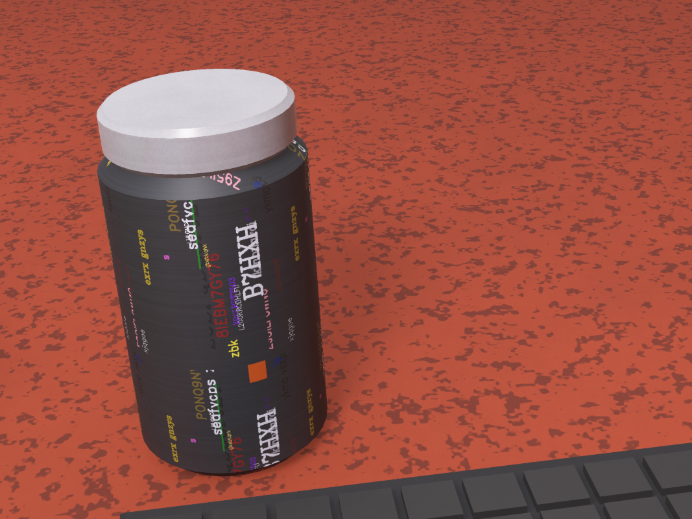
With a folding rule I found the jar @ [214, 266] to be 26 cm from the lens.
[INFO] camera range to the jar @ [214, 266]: 26 cm
